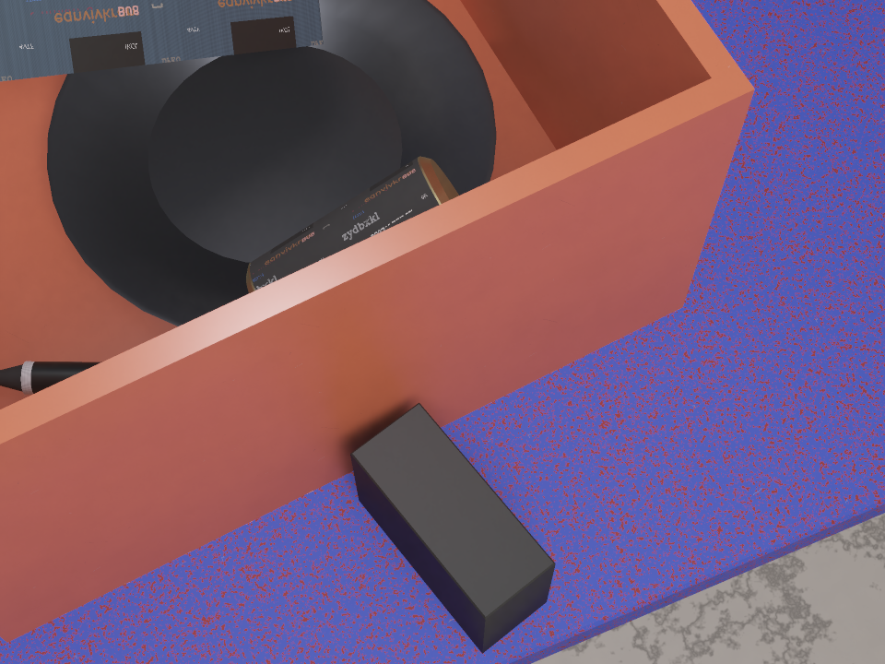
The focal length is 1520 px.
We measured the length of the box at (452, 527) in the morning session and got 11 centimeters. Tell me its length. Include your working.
Physical size = 11.0 cm (as stated)
So the length is 11.0 cm.
